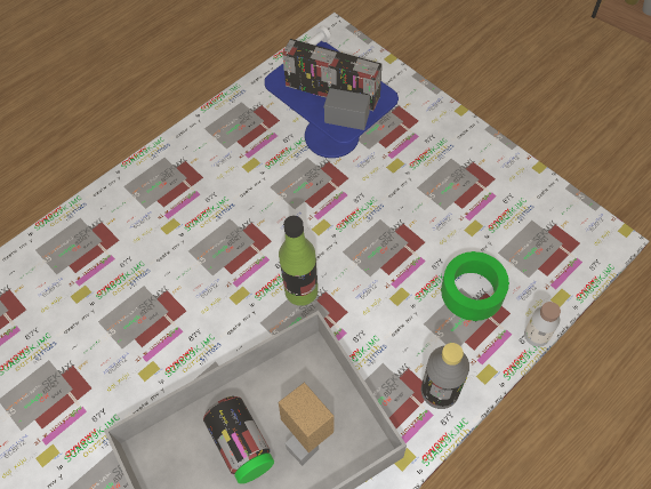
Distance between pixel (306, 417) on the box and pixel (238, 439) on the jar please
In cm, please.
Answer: 11.5 cm
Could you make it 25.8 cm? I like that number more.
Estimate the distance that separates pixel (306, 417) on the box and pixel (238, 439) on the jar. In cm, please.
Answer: 11.5 cm
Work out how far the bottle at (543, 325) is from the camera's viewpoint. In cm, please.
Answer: 119.8 cm
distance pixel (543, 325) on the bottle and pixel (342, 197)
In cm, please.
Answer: 45.1 cm
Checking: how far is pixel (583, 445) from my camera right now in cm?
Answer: 199.2 cm
